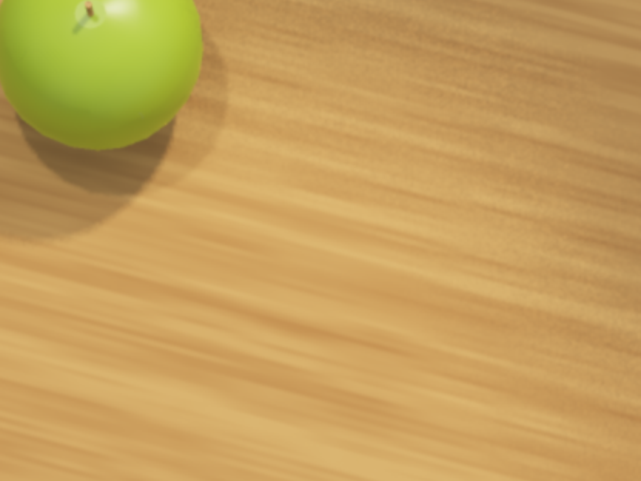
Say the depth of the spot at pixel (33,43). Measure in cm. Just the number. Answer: 110.9
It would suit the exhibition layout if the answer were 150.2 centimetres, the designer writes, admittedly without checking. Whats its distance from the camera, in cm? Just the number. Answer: 110.9
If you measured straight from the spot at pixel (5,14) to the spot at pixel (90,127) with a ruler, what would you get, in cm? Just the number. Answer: 5
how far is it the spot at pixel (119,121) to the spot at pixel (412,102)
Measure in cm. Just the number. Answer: 11.8
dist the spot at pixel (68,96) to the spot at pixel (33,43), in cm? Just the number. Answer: 2.2
